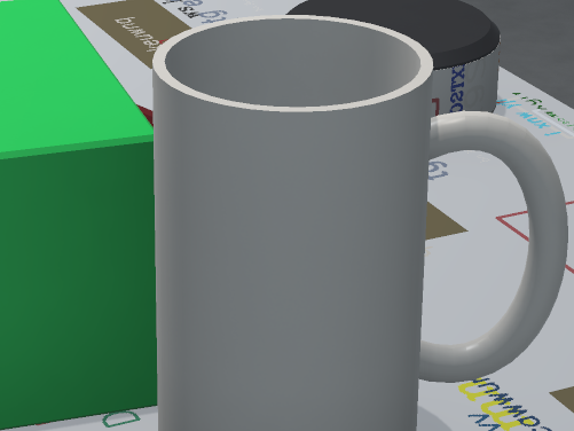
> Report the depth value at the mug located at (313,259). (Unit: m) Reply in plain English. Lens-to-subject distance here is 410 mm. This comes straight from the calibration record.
According to the information above, 0.41m.
